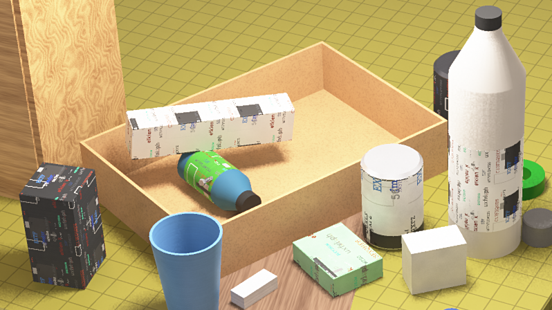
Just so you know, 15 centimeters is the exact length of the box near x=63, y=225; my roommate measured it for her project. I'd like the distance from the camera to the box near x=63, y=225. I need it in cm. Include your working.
Physical size = 15.0 cm, as given
Edges: (54, 163), (71, 287)
Apparent size = sqrt((71 - 54)^2 + (287 - 163)^2) = 125 px
Focal length ≈ 1830 px
Depth = focal length * physical size / apparent size = 1830 * 15.0 / 125 = 219.6 cm
